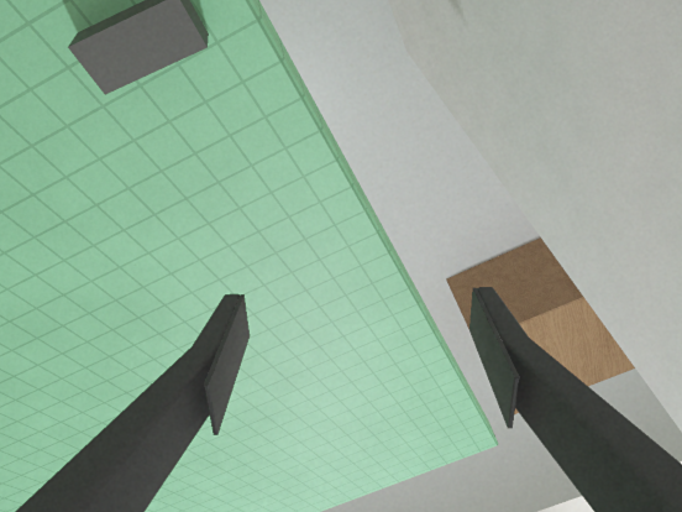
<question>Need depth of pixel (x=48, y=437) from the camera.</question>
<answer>Approximately 14.5 in.</answer>
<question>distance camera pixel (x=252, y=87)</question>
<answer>Approximately 8.4 in.</answer>
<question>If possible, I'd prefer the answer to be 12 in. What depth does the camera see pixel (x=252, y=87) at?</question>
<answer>Approximately 8.4 in.</answer>
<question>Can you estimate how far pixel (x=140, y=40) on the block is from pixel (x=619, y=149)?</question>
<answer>Approximately 11.8 in.</answer>
